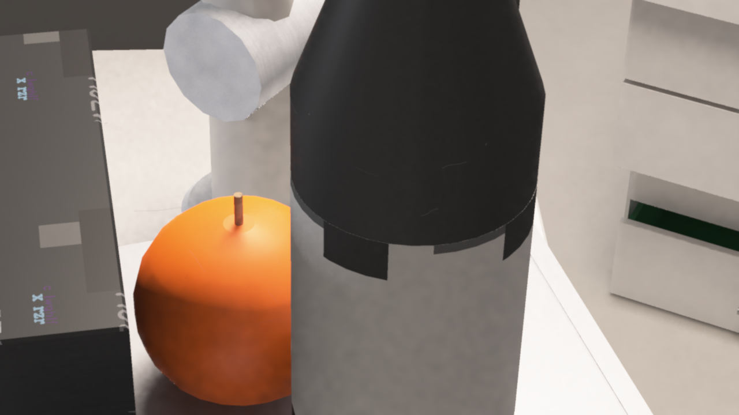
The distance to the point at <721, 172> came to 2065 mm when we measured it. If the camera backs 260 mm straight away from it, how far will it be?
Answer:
That would be 2325 mm.
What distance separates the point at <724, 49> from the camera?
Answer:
The depth is 1970 mm.
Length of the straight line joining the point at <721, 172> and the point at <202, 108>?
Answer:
Straight line: 1235 mm.
